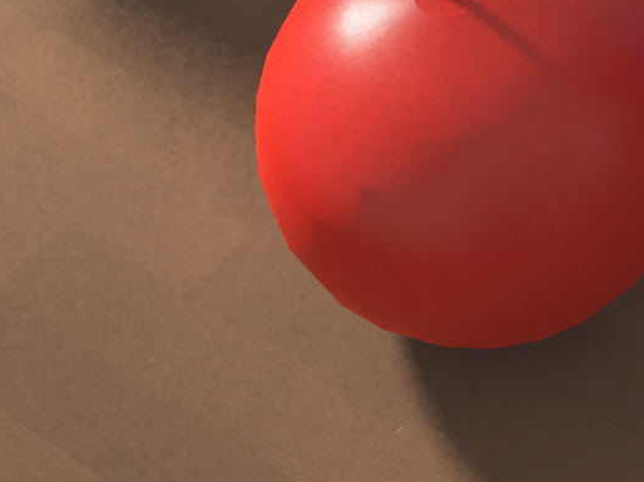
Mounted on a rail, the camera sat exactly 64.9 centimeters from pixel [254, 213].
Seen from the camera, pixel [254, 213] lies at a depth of 64.9 centimeters.
